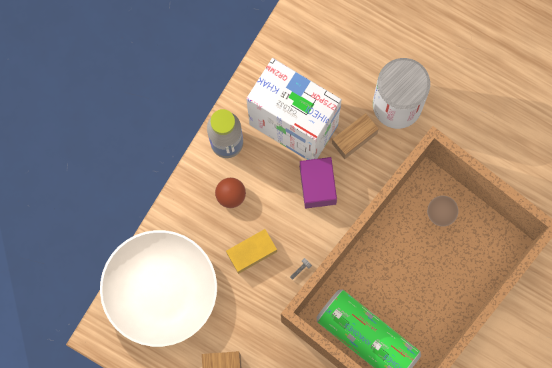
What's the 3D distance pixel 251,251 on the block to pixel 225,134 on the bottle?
The distance is about 0.17 m.
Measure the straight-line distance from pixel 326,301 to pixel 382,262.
0.09 m or so.
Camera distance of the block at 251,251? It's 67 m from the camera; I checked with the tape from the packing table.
Roughly 1.96 m. The 67 m figure must have the wrong number or unit.
